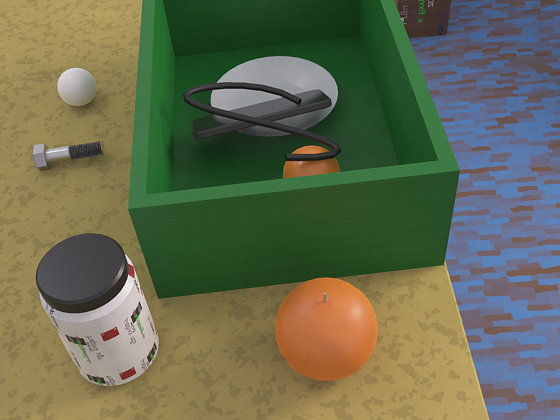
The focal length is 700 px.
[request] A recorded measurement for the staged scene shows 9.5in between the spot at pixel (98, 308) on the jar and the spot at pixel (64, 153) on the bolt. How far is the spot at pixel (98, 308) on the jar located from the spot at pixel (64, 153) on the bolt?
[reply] 9.5in
